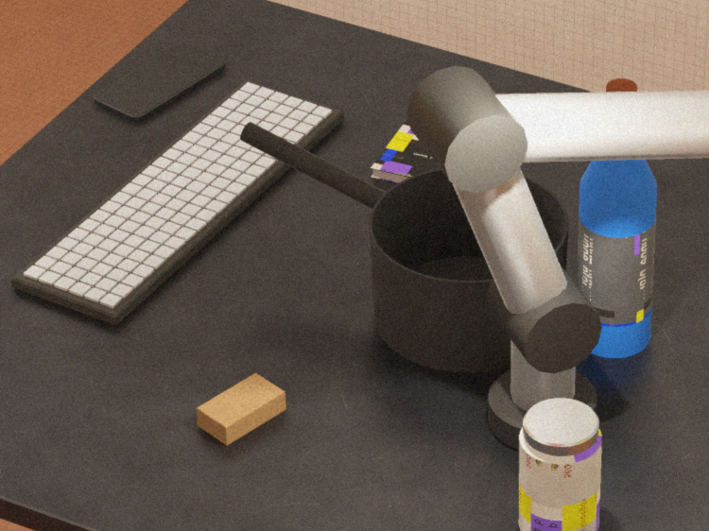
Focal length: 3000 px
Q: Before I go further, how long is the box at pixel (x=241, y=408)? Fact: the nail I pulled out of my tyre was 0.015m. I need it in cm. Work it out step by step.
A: Depth: about 291.2 cm
Edges: (205, 430), (276, 387)
Size in the image = sqrt((276 - 205)^2 + (430 - 387)^2) = 83 px
Real size = depth * size in the image / focal length = 291.2 * 83 / 3000 = 8.1 cm
